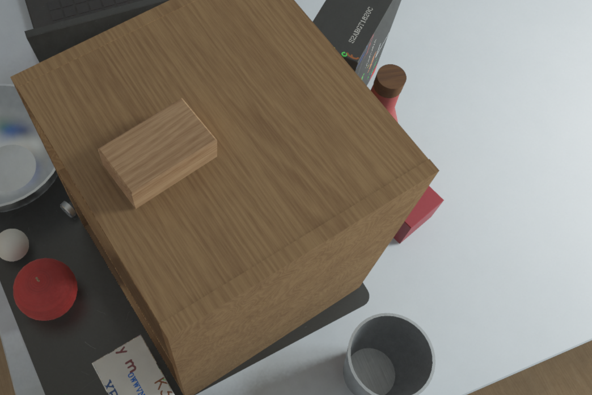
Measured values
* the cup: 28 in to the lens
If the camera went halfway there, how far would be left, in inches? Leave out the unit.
14
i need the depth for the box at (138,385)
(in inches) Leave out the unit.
25
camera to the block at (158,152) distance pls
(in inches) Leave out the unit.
17.8
